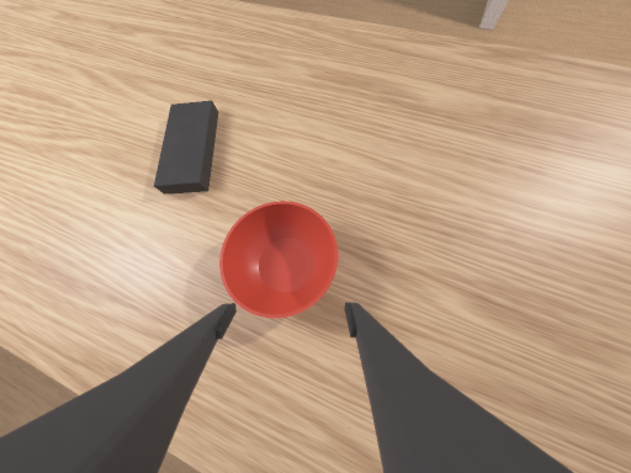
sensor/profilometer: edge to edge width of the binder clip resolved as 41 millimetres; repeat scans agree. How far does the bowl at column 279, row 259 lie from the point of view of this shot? Approx. 270 millimetres
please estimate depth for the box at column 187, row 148 Approx. 309 millimetres
